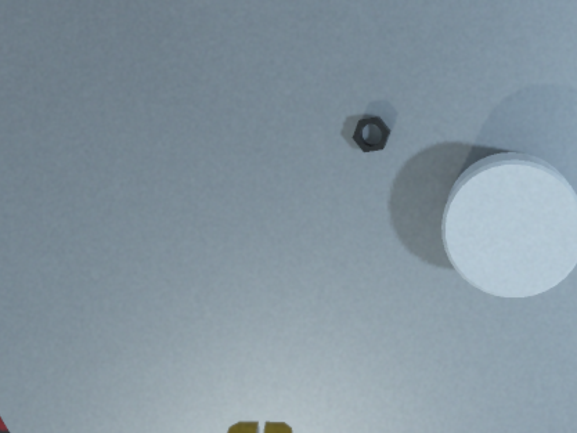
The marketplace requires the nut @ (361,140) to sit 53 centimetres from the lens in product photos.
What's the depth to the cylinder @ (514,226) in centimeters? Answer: Roughly 24.5 centimetres
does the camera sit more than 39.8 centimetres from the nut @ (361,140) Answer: No
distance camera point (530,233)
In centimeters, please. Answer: Roughly 24.4 centimetres
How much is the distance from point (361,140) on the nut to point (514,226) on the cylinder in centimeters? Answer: Roughly 6.9 centimetres
